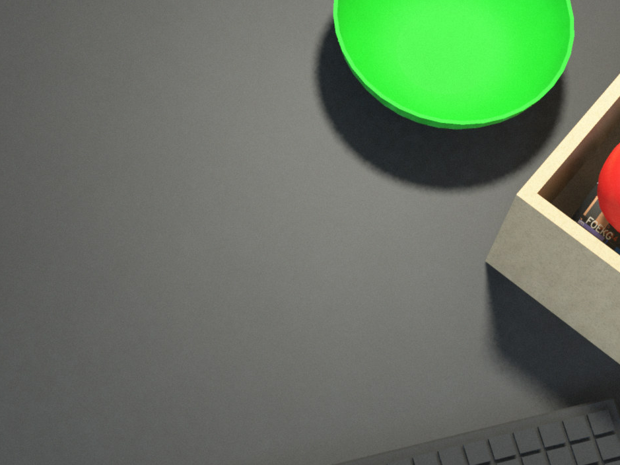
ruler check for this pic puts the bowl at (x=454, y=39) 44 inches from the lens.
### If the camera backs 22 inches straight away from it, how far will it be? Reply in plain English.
That comes to 66 inches.

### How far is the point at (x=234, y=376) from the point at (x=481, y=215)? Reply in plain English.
A string stretched from the point at (x=234, y=376) to the point at (x=481, y=215) would measure 8 inches.

